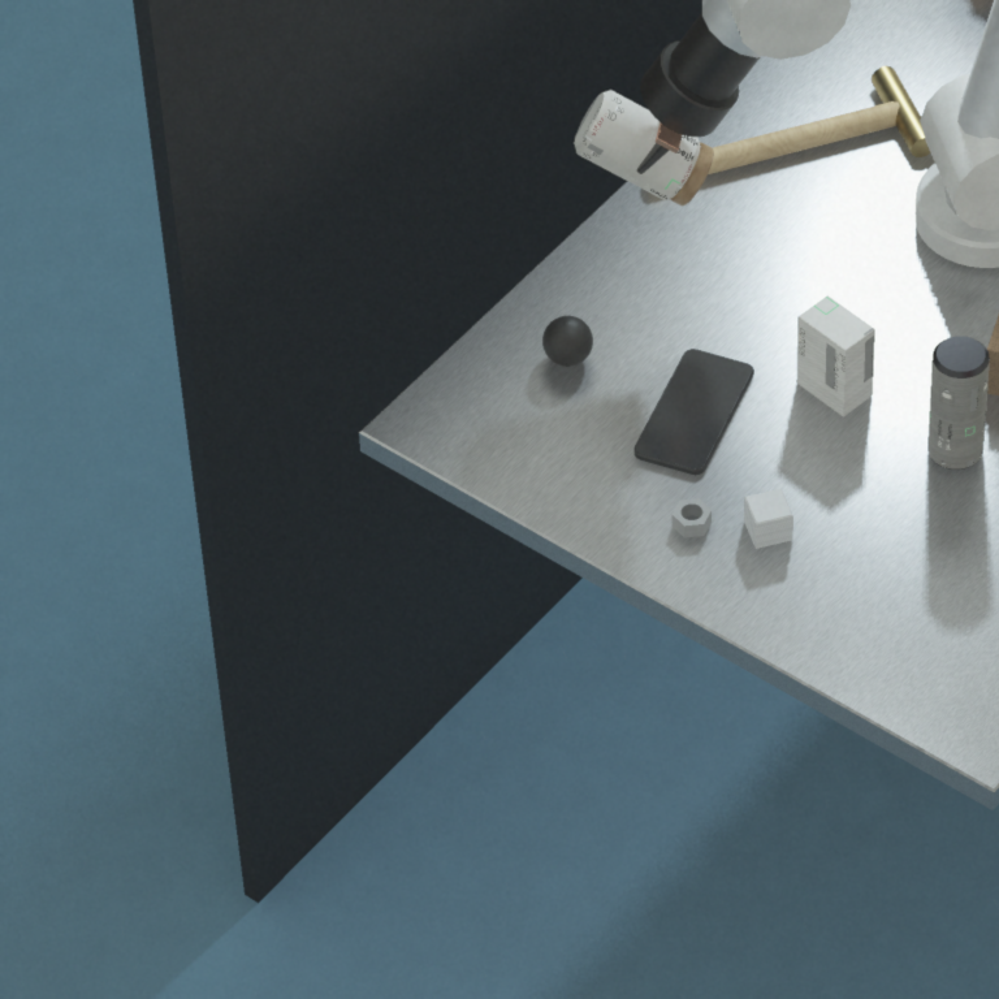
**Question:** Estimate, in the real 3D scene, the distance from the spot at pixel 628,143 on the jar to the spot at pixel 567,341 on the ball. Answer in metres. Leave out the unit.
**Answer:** 0.2

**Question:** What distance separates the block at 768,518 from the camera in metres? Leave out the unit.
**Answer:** 4.3

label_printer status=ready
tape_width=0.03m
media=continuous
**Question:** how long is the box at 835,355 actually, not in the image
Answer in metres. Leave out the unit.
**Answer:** 0.1

